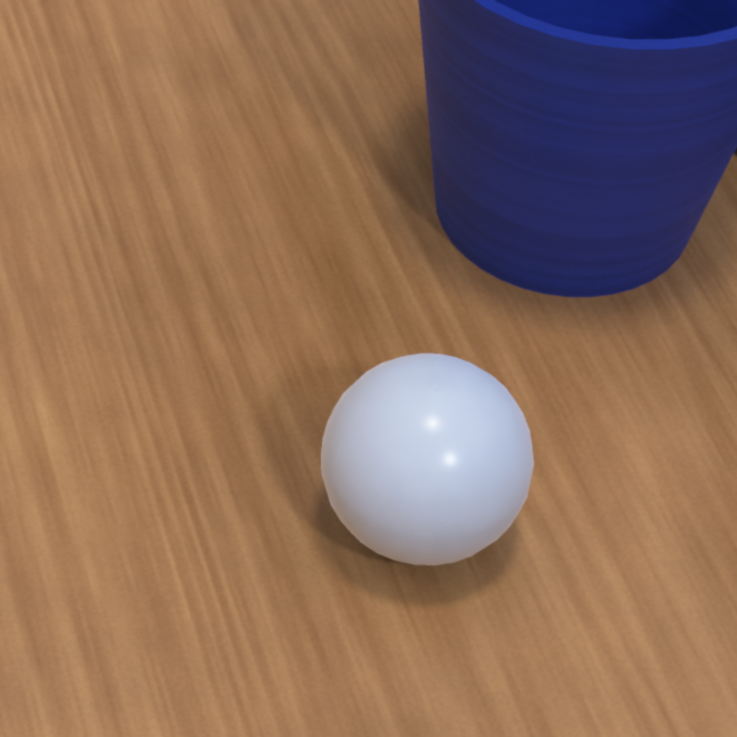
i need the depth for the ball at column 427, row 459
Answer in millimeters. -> 362
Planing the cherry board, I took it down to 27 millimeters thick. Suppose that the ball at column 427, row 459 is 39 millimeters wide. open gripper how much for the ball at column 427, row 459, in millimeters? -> 39
